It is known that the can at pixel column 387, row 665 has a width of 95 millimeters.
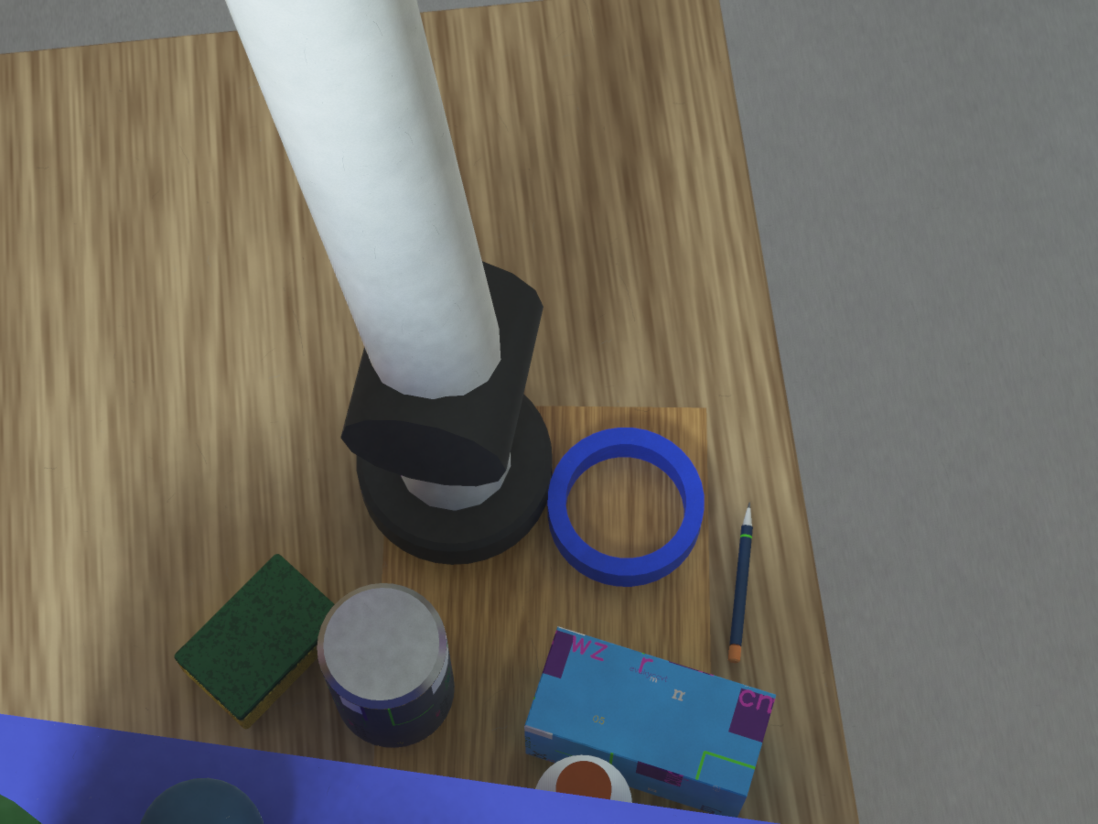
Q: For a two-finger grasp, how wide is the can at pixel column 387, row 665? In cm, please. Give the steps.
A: Real span = 9.5 cm (given)
Answer: 9.5 cm
